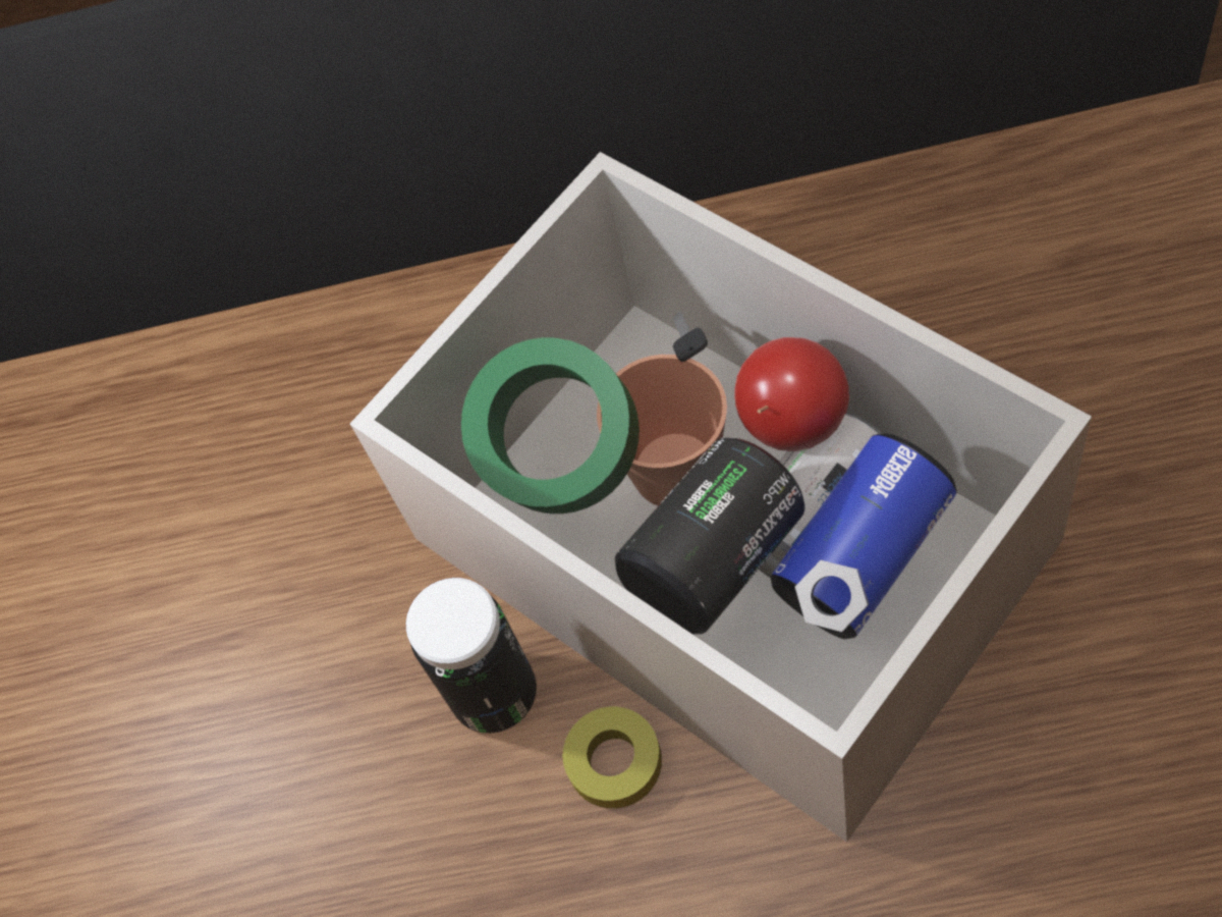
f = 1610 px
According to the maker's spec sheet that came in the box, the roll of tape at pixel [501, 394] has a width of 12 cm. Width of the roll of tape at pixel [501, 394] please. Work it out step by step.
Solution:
Actual span = 12.0 cm, as given
There's nothing to calculate: the width is 12.0 cm.
